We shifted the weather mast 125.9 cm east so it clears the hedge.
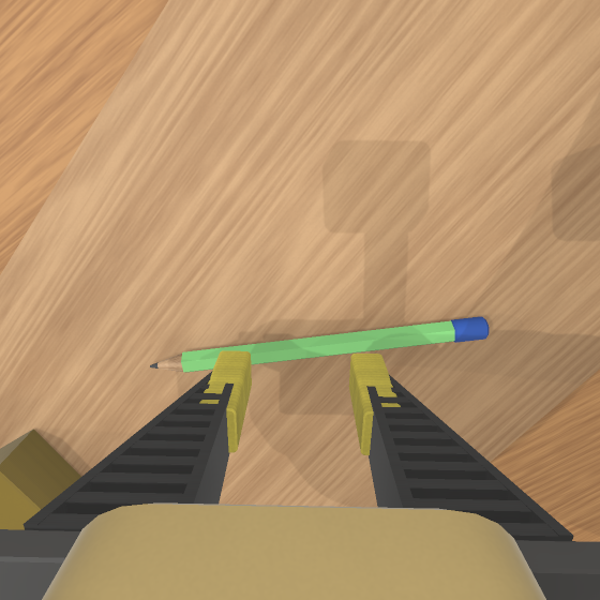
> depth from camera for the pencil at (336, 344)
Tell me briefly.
Estimated at 16.1 cm.
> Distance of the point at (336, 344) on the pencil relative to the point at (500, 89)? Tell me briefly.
Roughly 10.6 cm.
